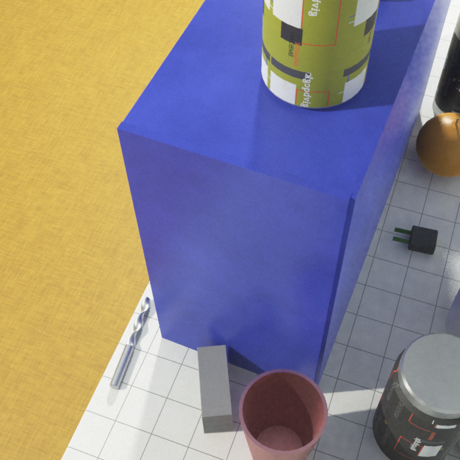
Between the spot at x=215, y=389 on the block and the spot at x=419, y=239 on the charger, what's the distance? 0.29 m
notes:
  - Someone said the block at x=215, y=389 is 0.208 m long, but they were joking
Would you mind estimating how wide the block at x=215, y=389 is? 0.027 m
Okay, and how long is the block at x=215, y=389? 0.081 m
